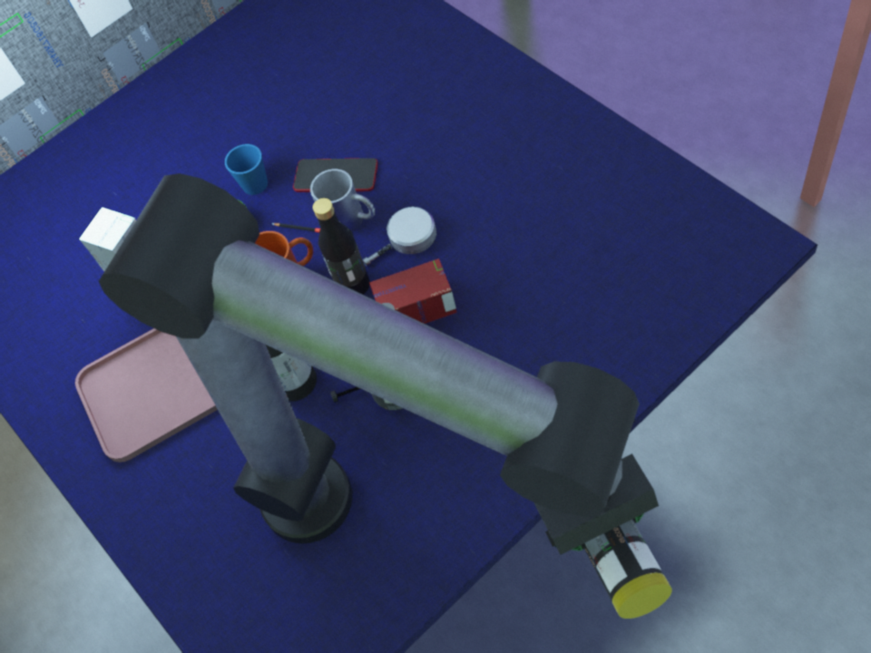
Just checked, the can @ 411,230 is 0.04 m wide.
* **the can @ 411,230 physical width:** 0.04 m
